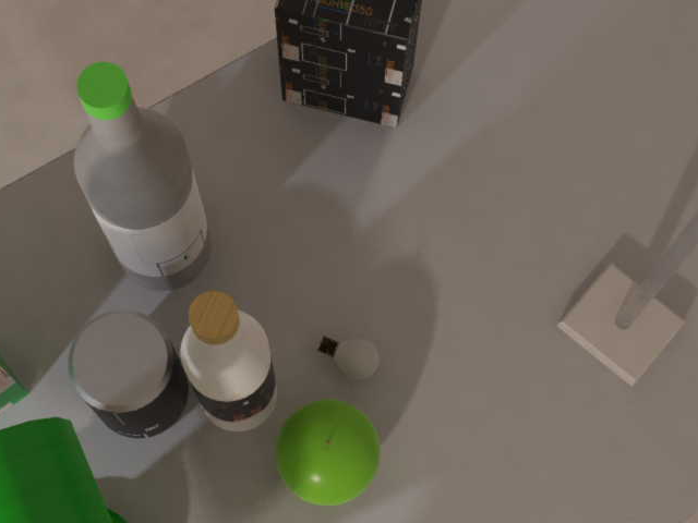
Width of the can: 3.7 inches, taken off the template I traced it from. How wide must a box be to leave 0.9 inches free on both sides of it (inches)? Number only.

5.5

